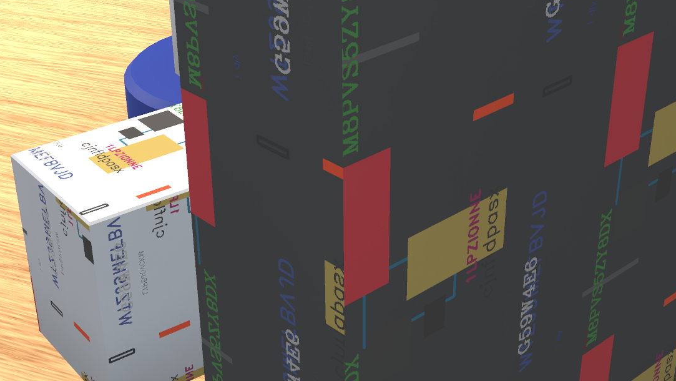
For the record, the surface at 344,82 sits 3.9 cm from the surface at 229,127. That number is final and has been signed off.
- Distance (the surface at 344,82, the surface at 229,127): 3.9 cm
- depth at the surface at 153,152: 35.4 cm
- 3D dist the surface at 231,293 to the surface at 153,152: 11.5 cm
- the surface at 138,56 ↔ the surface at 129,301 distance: 21.6 cm
